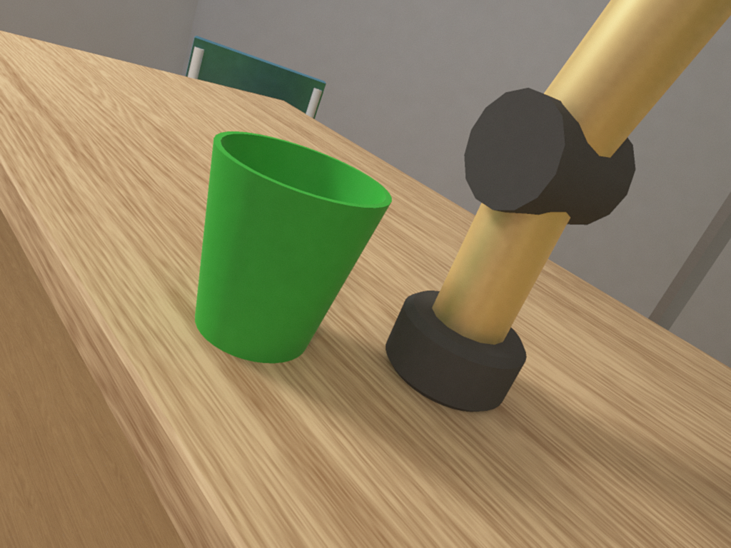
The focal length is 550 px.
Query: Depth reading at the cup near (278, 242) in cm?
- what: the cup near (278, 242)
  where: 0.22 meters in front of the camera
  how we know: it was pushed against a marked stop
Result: 22
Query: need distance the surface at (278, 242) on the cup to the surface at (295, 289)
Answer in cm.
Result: 2.4
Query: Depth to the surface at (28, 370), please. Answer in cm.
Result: 138.6
